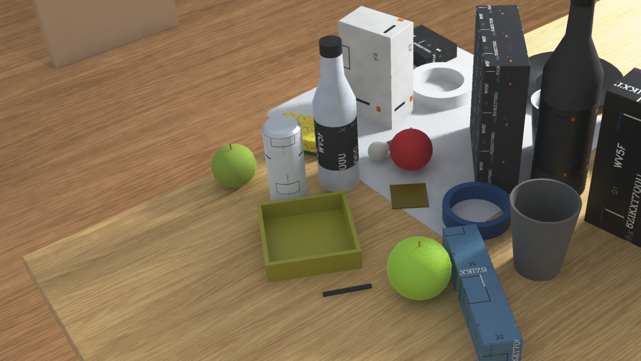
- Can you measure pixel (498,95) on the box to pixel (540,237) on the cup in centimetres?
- 20.1 cm
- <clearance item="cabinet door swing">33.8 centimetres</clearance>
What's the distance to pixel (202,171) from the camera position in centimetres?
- 280.5 cm
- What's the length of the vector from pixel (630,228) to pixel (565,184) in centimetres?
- 12.7 cm
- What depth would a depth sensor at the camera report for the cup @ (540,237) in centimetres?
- 100.9 cm
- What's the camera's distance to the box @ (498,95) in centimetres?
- 109.8 cm
